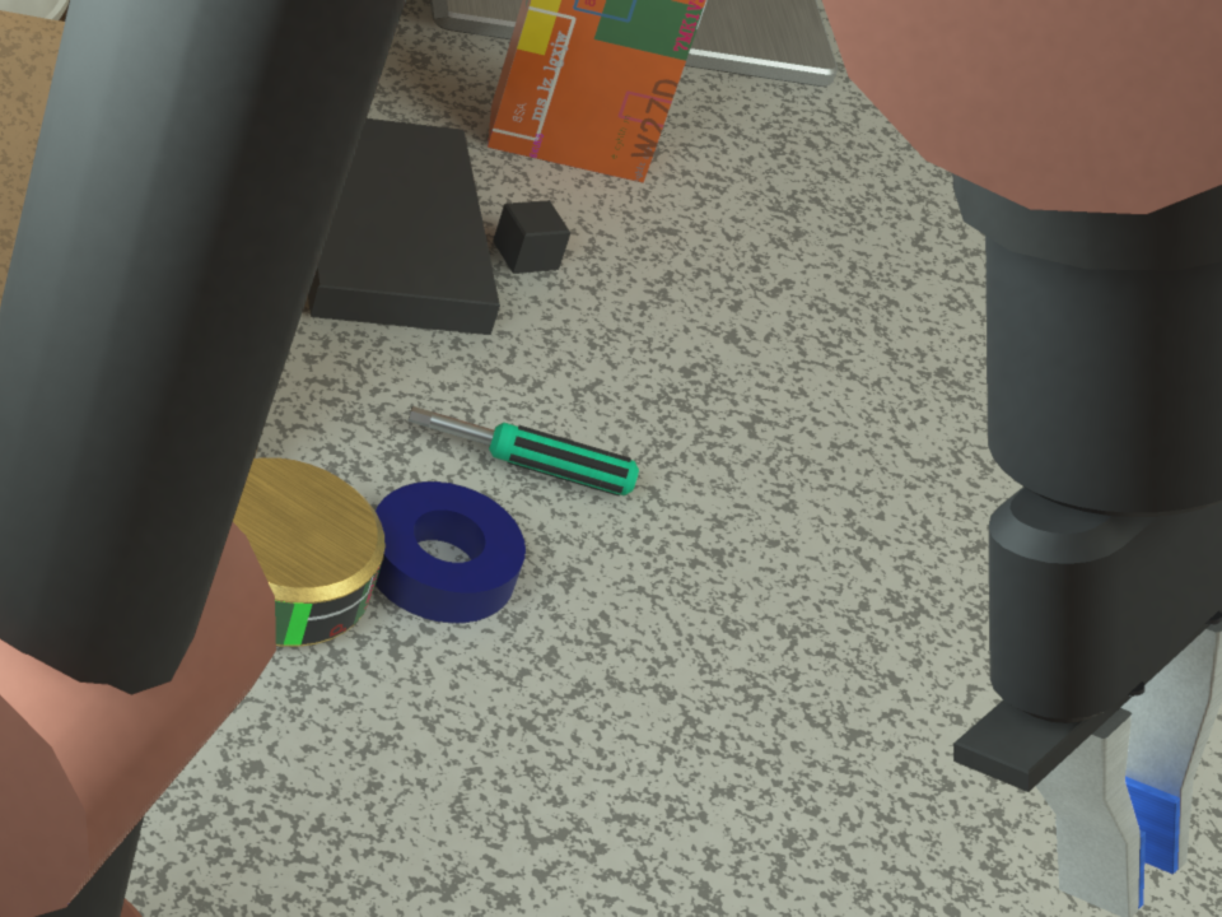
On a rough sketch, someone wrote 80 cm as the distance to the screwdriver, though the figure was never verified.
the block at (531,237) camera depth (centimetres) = 131.3
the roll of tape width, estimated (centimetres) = 6.3
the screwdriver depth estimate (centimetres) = 121
